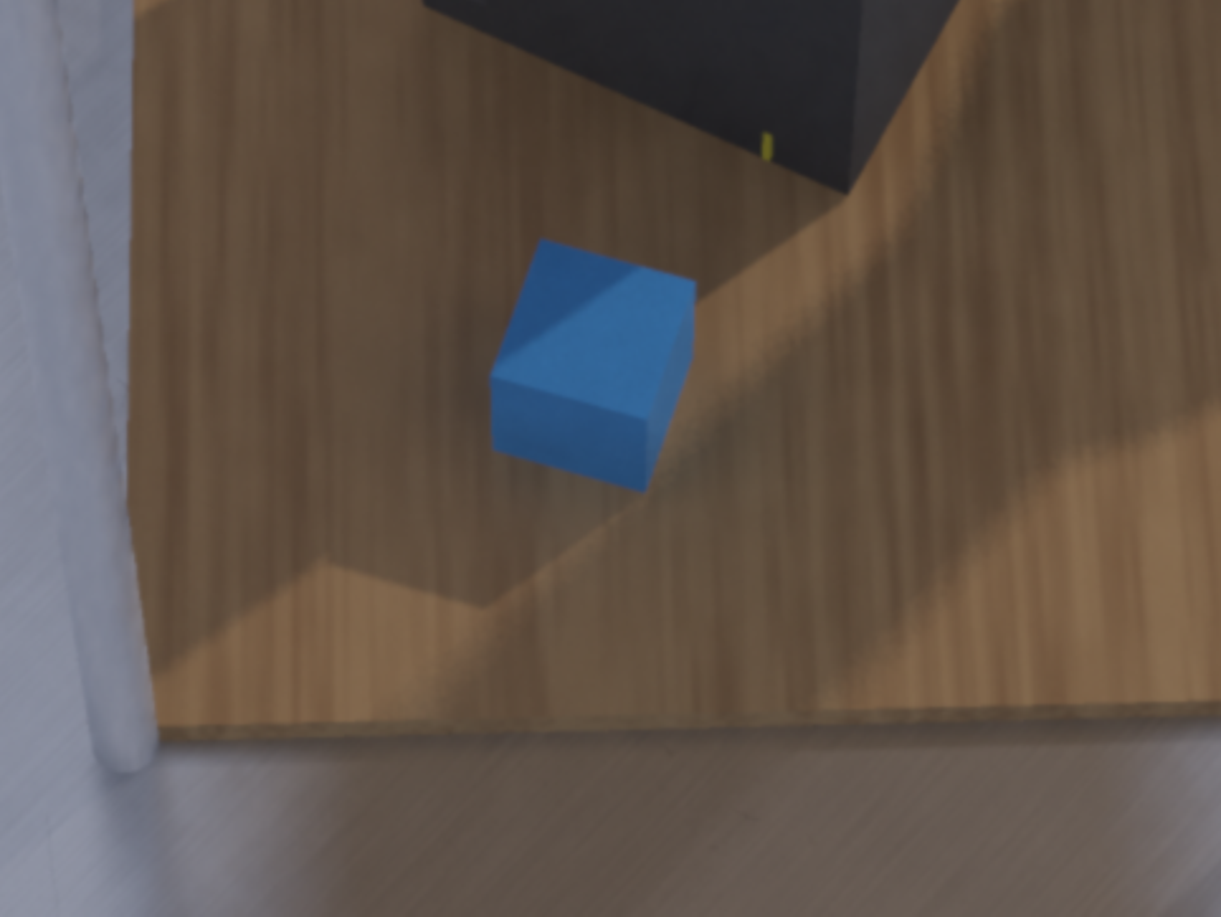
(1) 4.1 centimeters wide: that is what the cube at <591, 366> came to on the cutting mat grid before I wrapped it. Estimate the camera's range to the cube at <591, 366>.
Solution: 141 centimeters from the camera.
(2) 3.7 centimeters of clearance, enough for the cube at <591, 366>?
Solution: no
